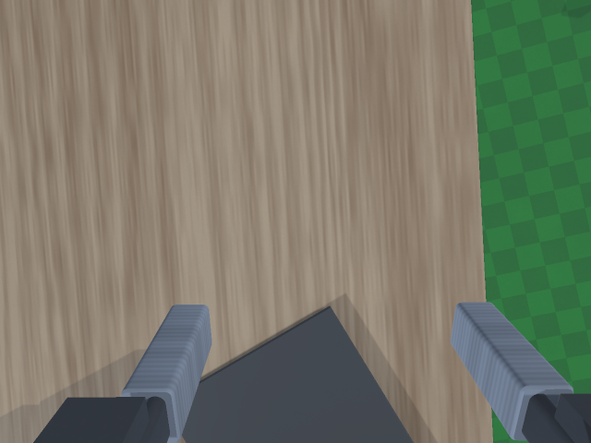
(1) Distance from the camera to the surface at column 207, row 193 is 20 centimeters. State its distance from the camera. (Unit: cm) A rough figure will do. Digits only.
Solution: 20
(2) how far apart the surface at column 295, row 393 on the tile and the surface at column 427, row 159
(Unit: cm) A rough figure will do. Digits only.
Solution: 14
